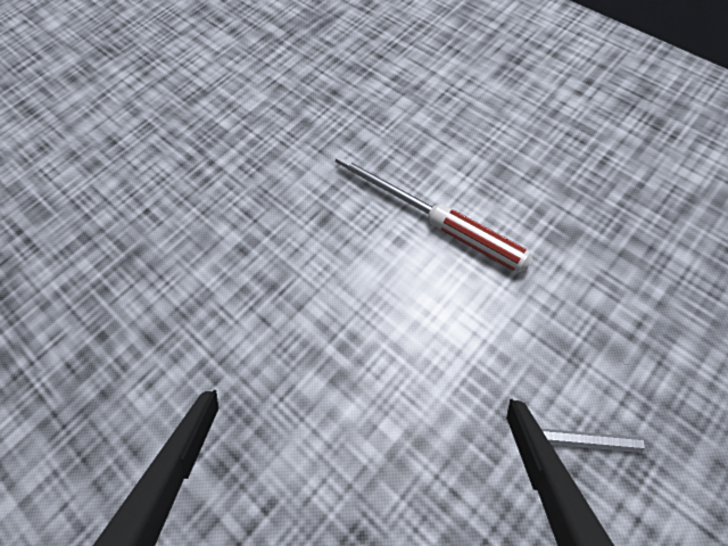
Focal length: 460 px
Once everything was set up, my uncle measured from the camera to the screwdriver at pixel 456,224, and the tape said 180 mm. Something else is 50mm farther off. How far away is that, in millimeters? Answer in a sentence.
It works out to 230mm.
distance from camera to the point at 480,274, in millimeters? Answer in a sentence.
The camera is separated from the point at 480,274 by 180mm.
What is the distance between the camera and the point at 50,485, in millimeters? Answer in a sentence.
The distance from the camera to the point at 50,485 is 156mm.
